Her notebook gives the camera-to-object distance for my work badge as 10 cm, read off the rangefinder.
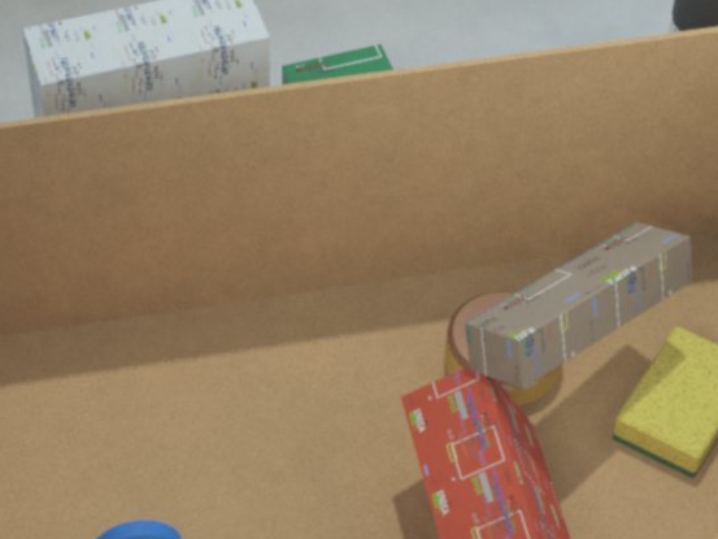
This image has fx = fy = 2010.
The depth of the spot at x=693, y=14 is 152 cm.
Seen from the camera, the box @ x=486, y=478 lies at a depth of 129 cm.
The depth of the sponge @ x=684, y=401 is 143 cm.
